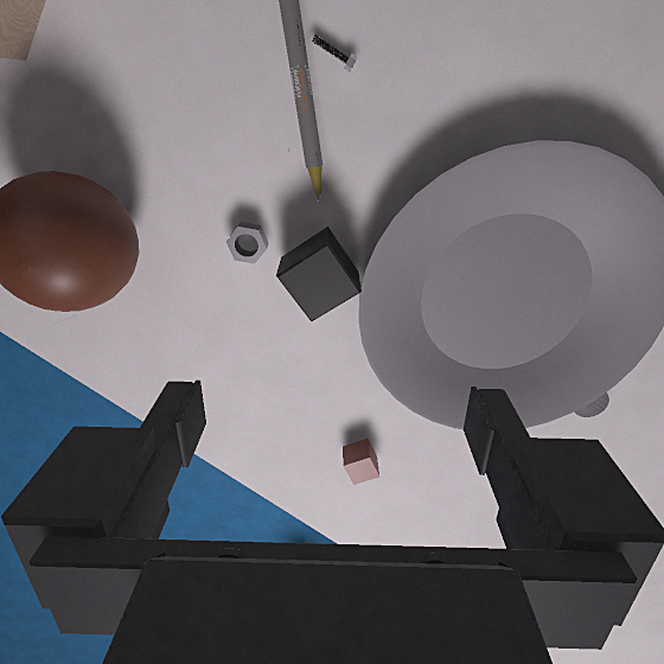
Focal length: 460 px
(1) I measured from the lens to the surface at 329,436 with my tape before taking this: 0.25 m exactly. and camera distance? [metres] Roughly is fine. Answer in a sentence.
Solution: The answer is 0.25 m.
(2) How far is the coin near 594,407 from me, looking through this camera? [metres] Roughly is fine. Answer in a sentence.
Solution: The camera is 0.24 m from the coin near 594,407.
